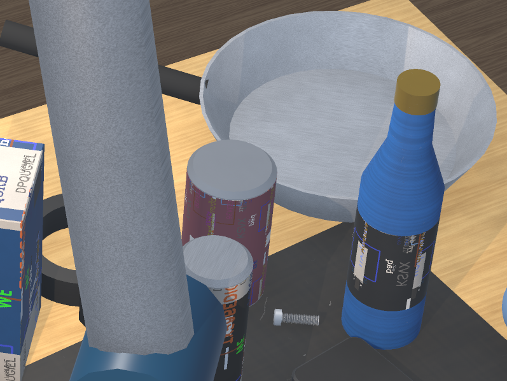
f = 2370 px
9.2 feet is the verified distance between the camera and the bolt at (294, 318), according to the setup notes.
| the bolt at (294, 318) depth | 9.2 feet |
